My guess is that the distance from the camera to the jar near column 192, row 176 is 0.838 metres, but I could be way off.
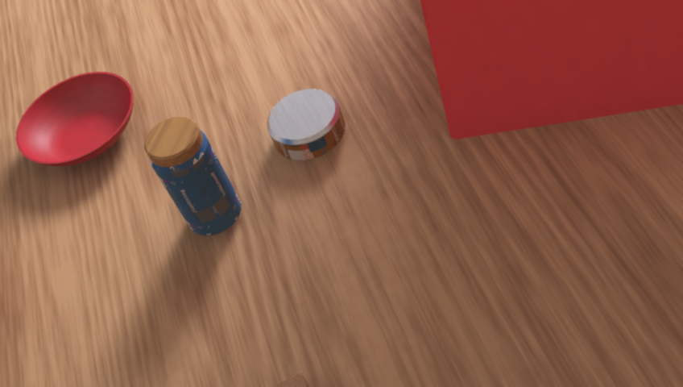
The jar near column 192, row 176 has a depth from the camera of 0.878 metres.
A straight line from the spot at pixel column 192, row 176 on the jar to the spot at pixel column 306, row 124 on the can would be 0.158 metres long.
